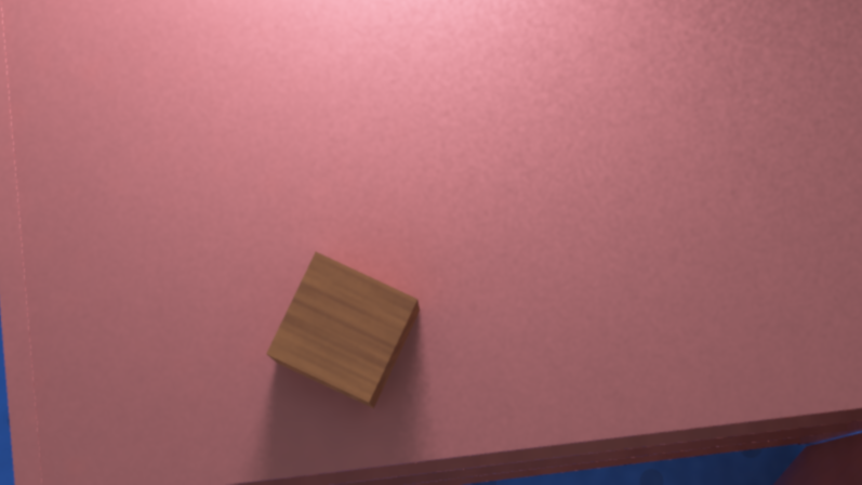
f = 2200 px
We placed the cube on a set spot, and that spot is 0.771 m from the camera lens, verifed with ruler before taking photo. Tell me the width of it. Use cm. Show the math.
Distance from the camera = 77.1 cm (your figure)
Edges: (289, 303), (398, 355)
Span in the image = √((398 − 289)² + (355 − 303)²) = 121 px
True span = distance from the camera × span in the image ÷ focal length = 77.1 × 121 ÷ 2200 = 4.2 cm
